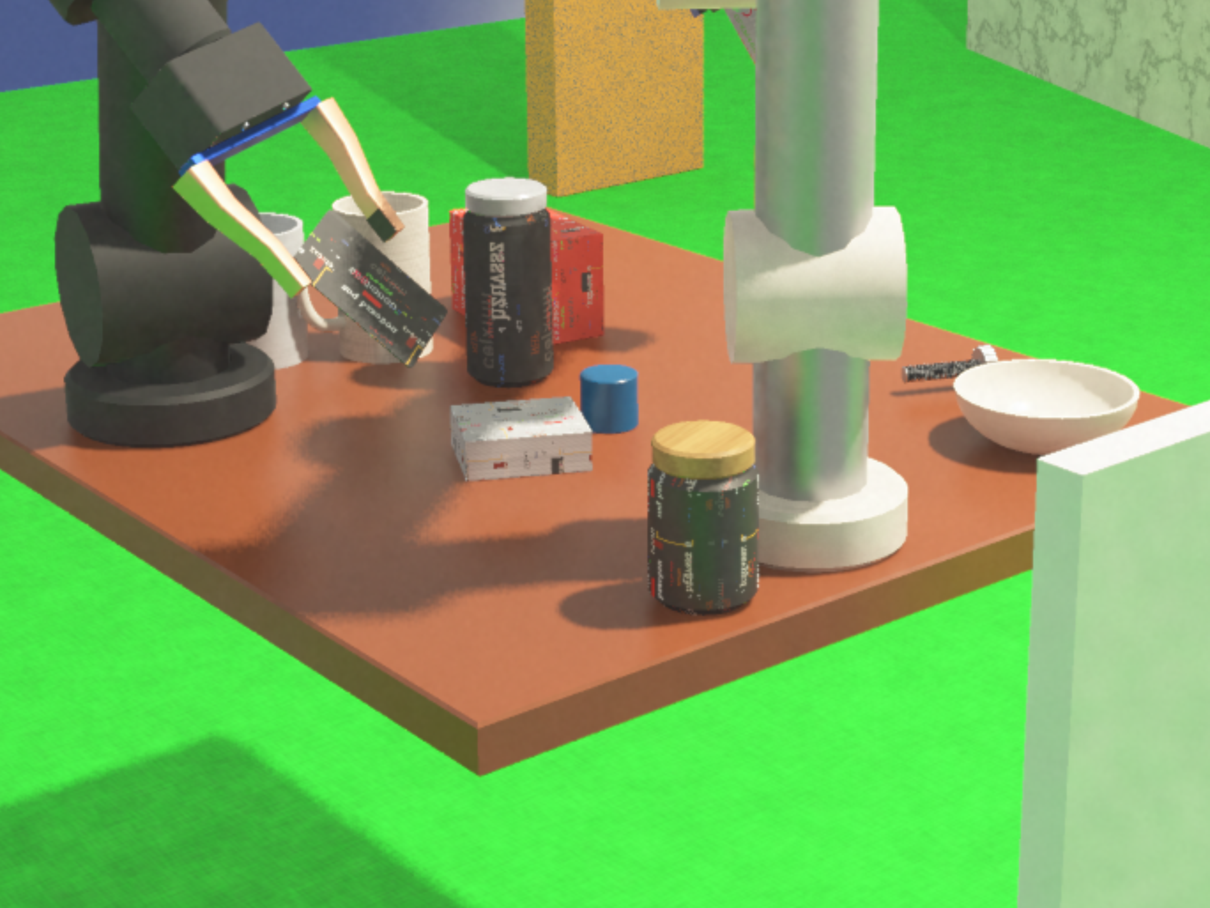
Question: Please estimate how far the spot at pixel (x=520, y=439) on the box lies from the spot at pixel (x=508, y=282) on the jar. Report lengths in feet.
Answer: Around 0.6 ft

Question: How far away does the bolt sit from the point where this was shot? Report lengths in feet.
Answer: Around 5.3 ft

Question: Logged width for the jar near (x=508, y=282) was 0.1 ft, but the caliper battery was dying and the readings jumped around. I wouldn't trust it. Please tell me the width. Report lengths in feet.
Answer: Around 0.2 ft

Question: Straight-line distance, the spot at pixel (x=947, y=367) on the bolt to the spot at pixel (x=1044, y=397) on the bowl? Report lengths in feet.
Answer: Around 0.3 ft

